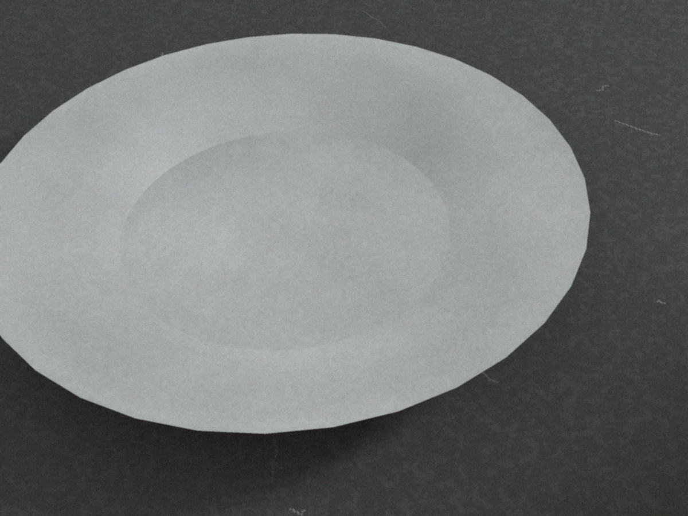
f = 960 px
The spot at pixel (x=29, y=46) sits 36.3 centimetres from the camera.
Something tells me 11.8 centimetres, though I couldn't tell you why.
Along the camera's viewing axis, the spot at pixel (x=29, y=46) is 36.3 centimetres out.
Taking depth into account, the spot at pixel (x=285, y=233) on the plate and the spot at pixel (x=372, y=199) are 2.9 centimetres apart.
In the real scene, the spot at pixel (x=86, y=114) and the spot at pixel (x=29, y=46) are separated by 8.2 centimetres, point to point.
